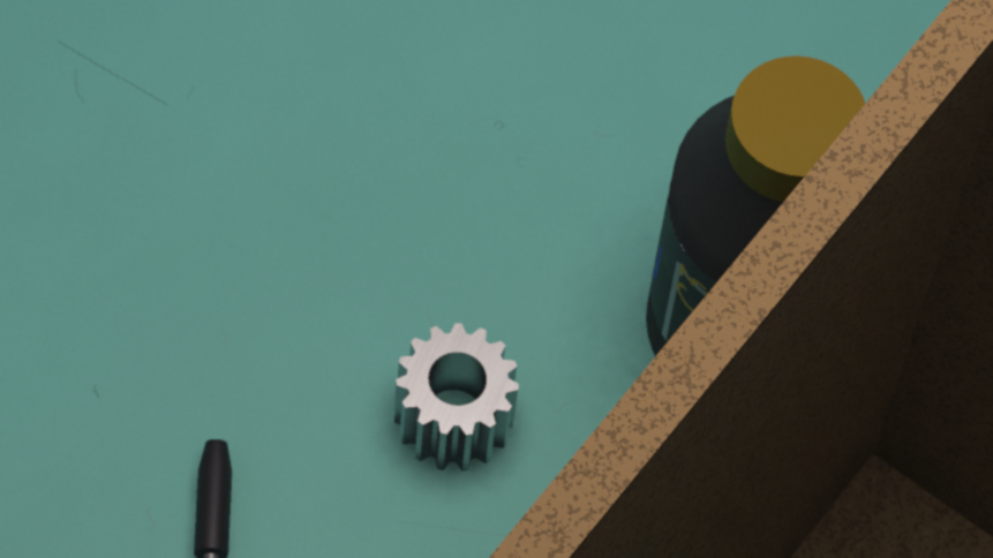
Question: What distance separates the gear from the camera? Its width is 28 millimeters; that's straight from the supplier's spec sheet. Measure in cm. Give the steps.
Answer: Physical size ≈ 2.8 cm (as stated)
Endpoints: (396, 389), (515, 405)
Size in pixels = √((515 − 396)² + (405 − 389)²) = 120 px
Focal length ≈ 3860 px
Distance = focal length × physical size / size in pixels = 3860 × 2.8 / 120 = 90.1 cm
